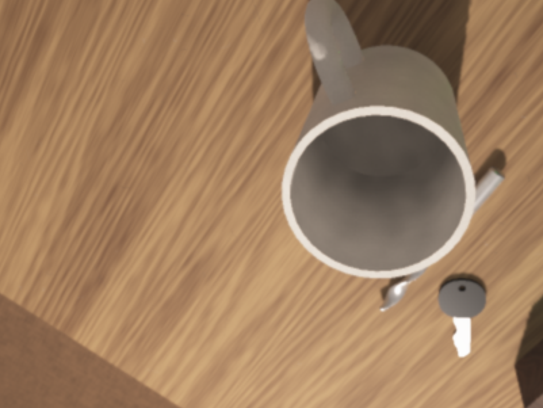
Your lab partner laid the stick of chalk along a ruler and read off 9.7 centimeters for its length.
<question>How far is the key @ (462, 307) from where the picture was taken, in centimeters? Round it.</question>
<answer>37</answer>
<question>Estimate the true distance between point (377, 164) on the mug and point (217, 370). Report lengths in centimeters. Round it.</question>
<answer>18</answer>
